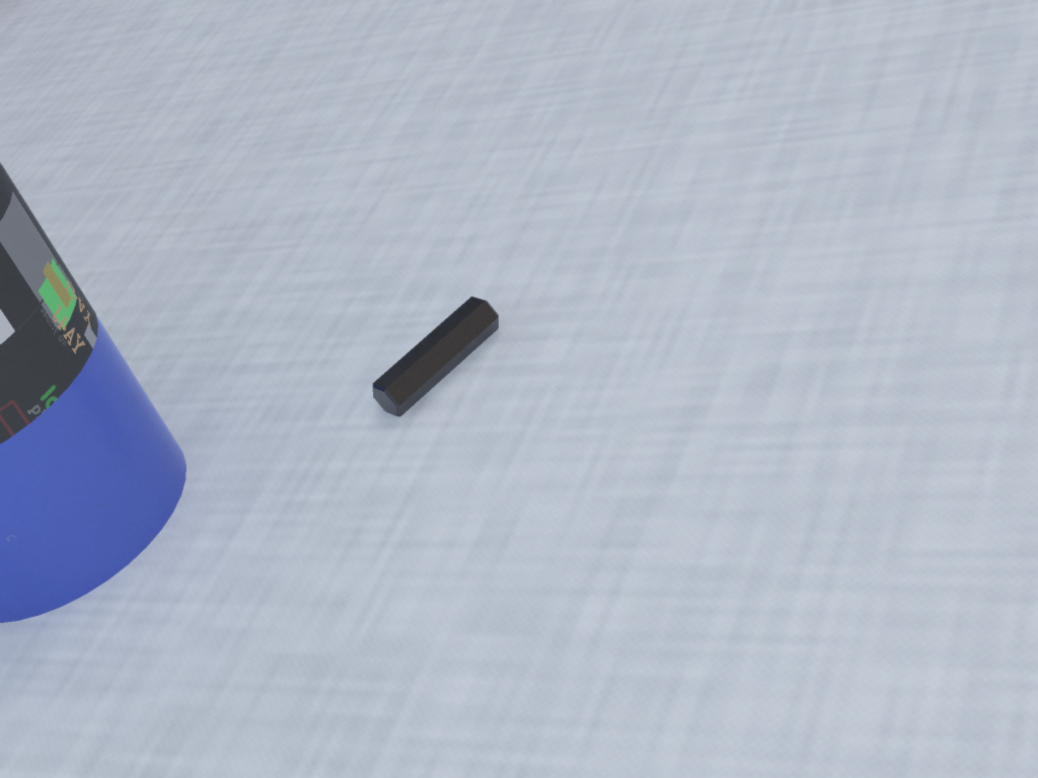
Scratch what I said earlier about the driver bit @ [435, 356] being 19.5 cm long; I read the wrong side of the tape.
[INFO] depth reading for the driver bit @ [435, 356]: 36.4 cm
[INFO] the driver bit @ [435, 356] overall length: 3.3 cm
